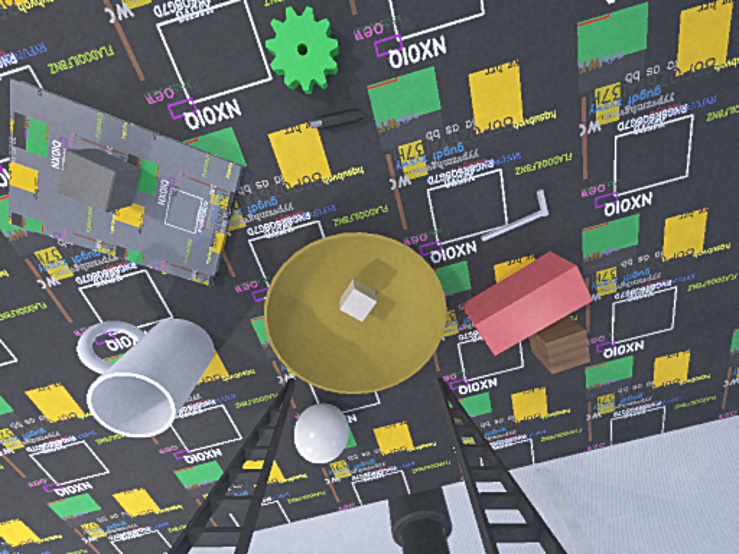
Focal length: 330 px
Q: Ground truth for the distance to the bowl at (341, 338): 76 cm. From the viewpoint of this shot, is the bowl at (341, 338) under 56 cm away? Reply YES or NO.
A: NO
